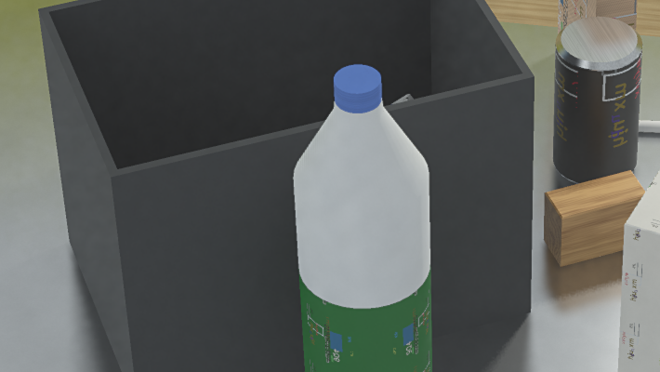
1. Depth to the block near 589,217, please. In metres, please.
It's roughly 2 m from the lens.
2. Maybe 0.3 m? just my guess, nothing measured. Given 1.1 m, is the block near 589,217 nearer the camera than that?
No
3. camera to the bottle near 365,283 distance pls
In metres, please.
Roughly 1.7 m from the viewpoint.
